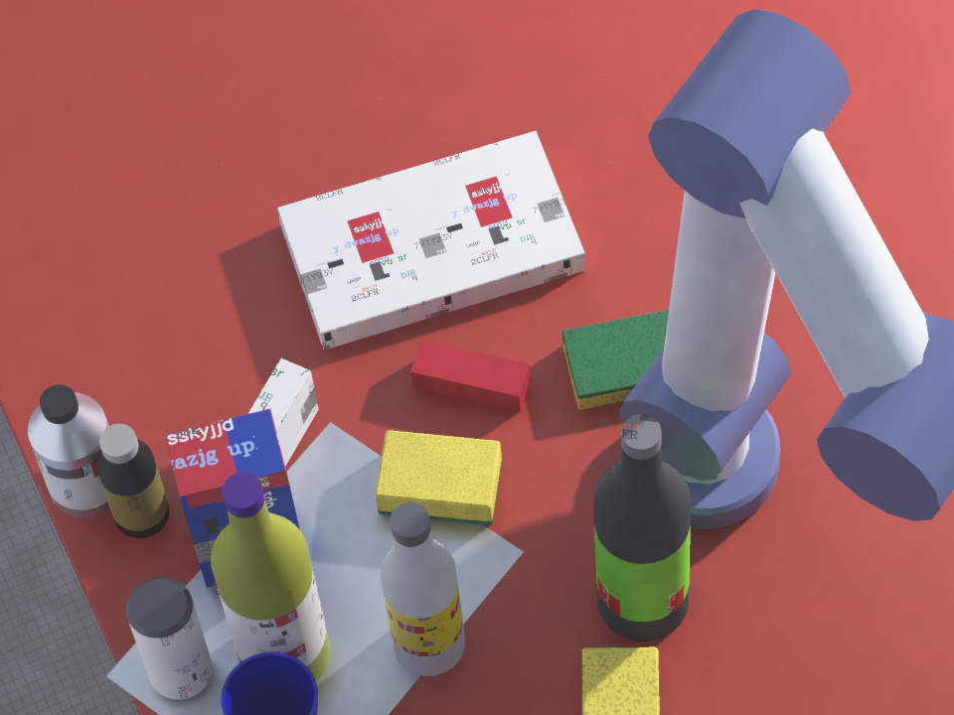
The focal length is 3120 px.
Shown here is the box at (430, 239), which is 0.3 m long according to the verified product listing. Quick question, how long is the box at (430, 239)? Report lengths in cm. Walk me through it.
Physical size = 30.0 cm (from the question)
So the length is 30.0 cm.
